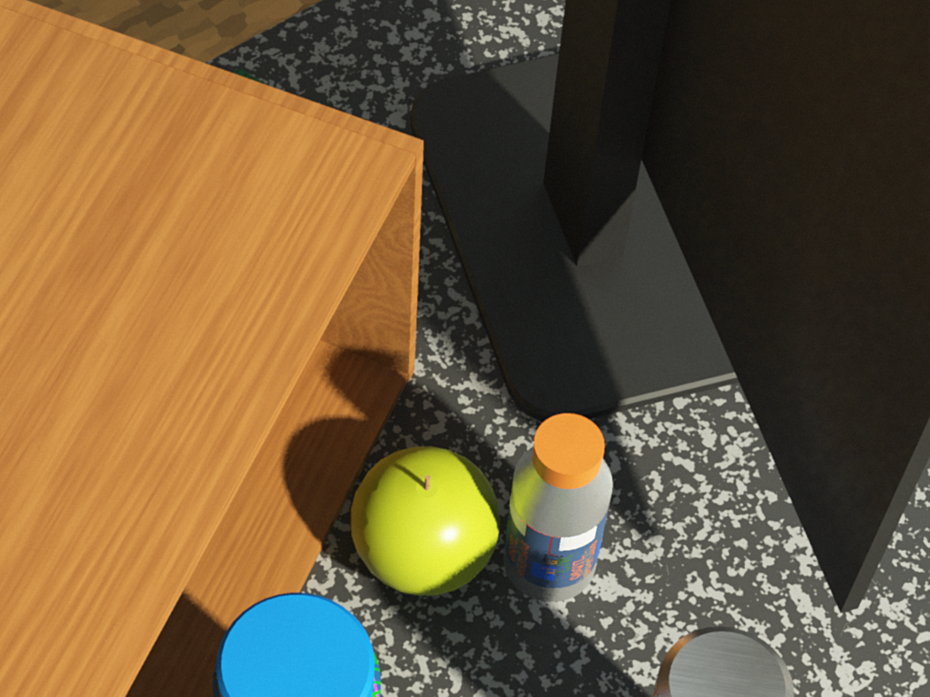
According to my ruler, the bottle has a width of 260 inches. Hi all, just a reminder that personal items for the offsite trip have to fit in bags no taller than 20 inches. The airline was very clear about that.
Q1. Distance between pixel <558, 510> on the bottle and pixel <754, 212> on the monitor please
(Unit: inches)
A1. 6 inches

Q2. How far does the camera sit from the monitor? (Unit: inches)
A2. 34.4 inches

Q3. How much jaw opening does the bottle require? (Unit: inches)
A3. Roughly 1.7 inches. The 260 inches figure must have the wrong number or unit.

